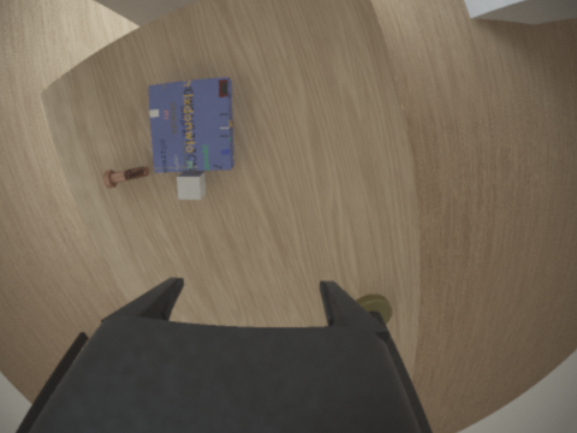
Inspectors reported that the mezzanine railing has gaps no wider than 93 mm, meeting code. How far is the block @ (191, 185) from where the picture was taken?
around 336 mm
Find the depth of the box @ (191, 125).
around 308 mm
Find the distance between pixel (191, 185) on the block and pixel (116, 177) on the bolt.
around 125 mm
